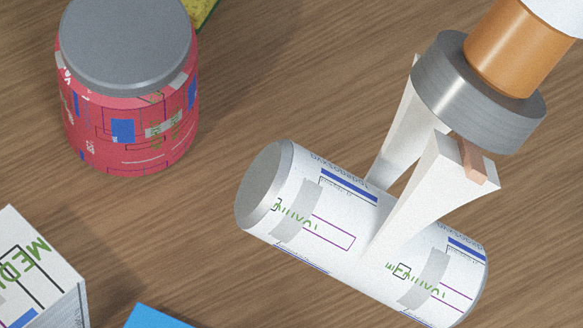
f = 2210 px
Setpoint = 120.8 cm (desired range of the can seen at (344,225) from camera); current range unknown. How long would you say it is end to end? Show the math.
Depth ≈ 117.4 cm
Edge pixels: (245, 173), (478, 298)
Size in the image = √((478 − 245)² + (298 − 173)²) = 264 px
Real size = depth × size in the image ÷ focal length = 117.4 × 264 ÷ 2210 = 14.0 cm
